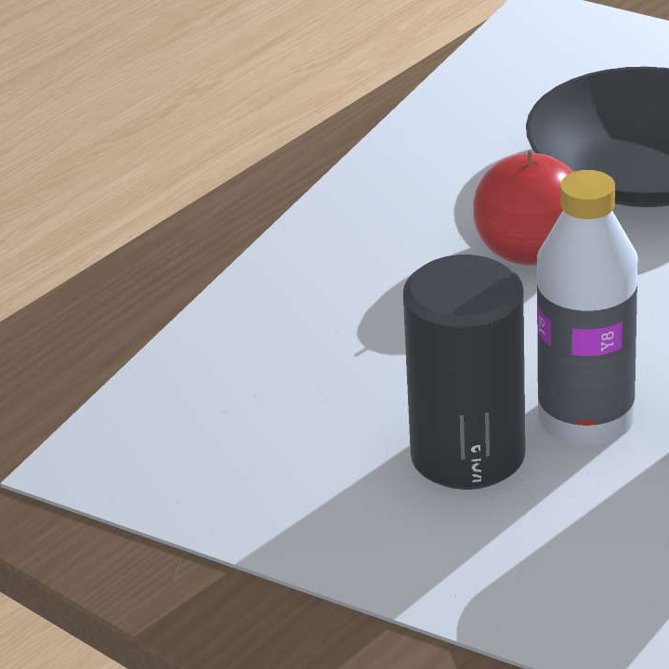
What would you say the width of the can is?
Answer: 0.2ft
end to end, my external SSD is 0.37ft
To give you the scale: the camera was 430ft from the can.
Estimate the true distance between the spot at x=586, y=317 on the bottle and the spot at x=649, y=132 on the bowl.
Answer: 1.1ft
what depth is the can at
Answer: 430ft can't be right. It looks like about 4.5ft.
